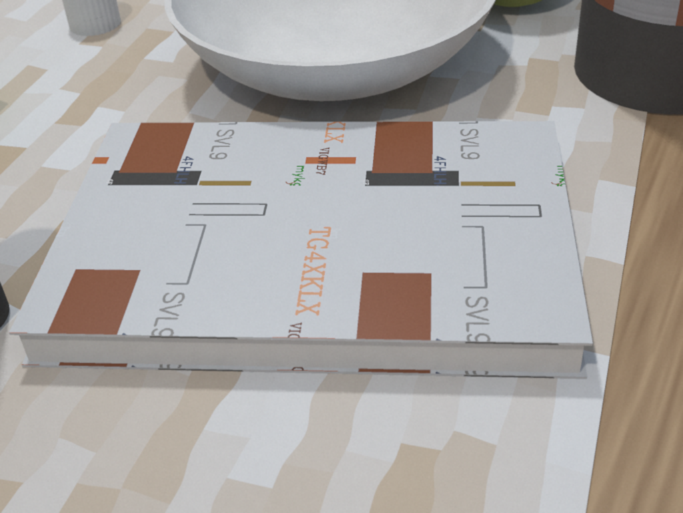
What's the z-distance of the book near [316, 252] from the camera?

It's roughly 313 mm from the lens.

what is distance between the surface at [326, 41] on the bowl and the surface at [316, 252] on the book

Straight line: 171 mm.

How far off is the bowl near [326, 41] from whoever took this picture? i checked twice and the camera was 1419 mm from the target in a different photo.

Maybe 451 mm.

